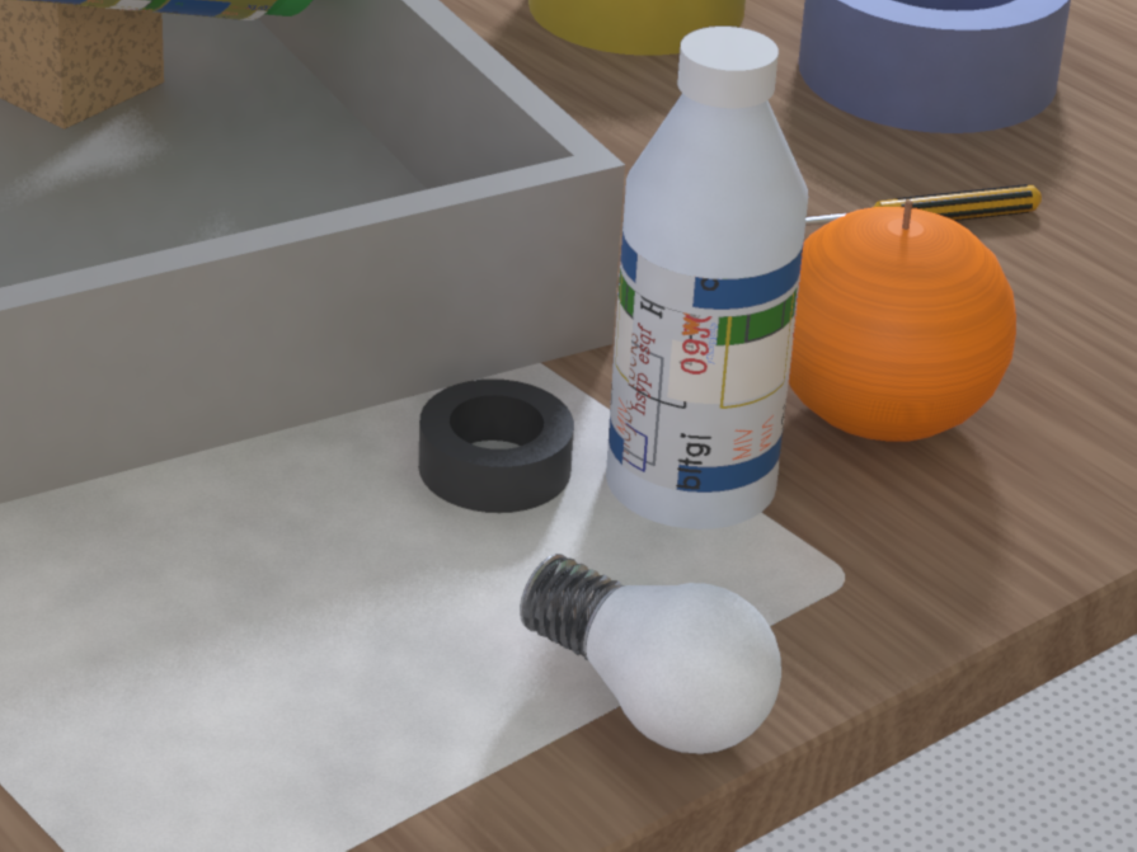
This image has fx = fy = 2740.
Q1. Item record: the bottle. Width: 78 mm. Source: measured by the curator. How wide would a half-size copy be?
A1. Going by the figure you gave, it's 39 mm.

